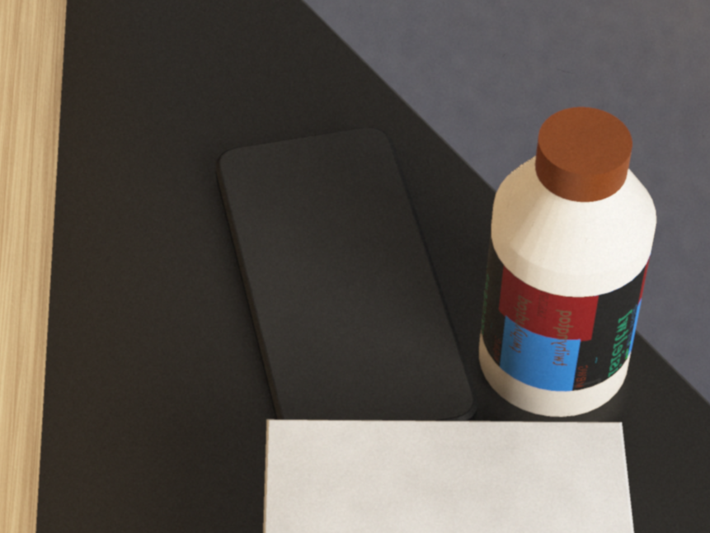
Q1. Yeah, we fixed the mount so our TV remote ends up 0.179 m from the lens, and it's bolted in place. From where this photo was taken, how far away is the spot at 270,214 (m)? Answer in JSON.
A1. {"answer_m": 0.751}

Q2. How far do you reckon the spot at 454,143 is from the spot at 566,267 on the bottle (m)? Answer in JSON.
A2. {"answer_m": 0.769}

